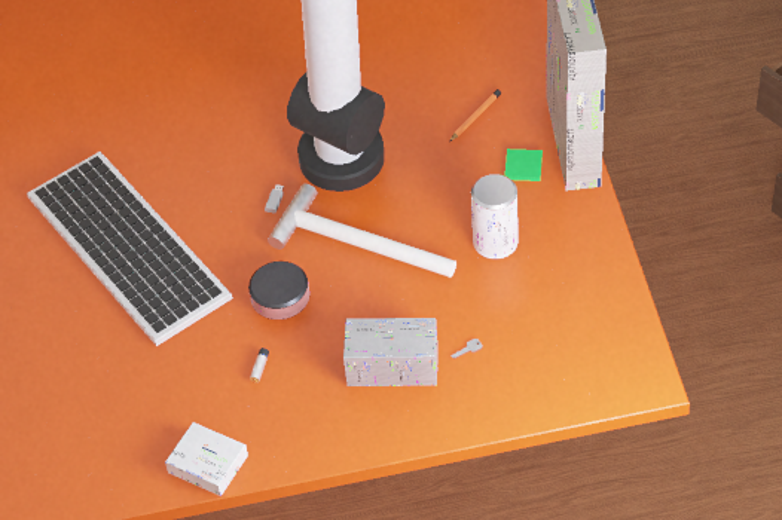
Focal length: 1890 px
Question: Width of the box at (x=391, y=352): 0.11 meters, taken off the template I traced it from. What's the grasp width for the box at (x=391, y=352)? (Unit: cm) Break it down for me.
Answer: Physical span ≈ 11.0 cm (your figure)
There's nothing to calculate: the width is 11.0 cm.
